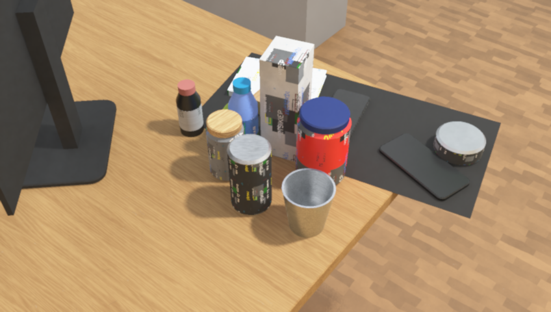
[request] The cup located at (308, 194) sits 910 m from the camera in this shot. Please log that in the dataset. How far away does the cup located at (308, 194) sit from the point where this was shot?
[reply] That 910 m doesn't fit this picture. I'd estimate 907 mm.
